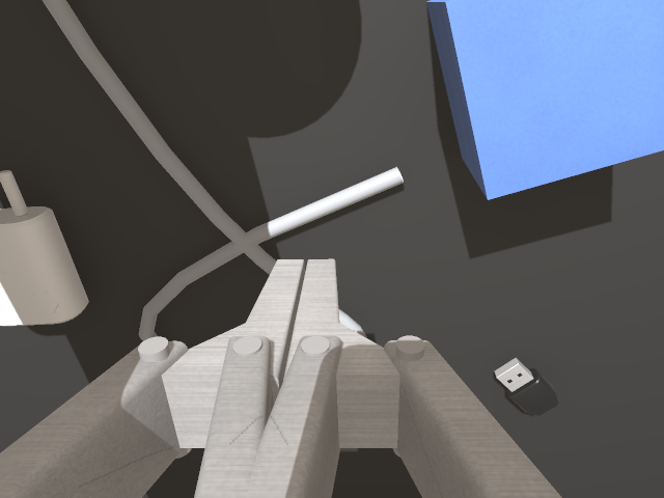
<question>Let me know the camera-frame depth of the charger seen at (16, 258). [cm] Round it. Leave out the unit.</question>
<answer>18</answer>
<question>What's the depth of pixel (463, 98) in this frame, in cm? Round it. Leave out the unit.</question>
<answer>13</answer>
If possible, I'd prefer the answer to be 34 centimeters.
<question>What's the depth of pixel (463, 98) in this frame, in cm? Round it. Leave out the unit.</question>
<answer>13</answer>
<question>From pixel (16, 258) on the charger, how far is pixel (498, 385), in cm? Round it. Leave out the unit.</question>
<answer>21</answer>
